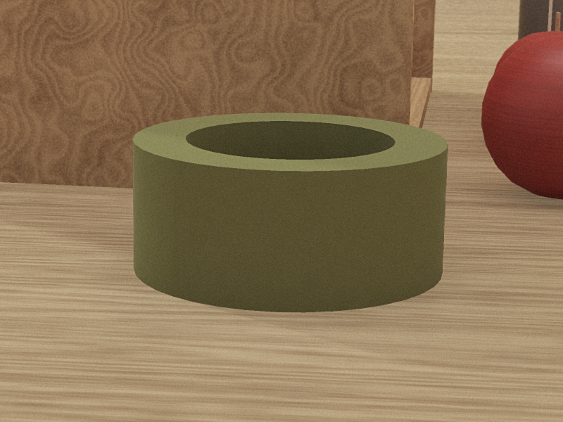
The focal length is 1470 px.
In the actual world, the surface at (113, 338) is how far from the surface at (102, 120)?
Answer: The distance is about 22.2 cm.
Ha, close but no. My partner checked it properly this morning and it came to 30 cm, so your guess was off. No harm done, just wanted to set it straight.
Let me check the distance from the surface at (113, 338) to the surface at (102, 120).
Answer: 30 cm
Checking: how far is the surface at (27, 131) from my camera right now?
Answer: The depth is 90.3 cm.
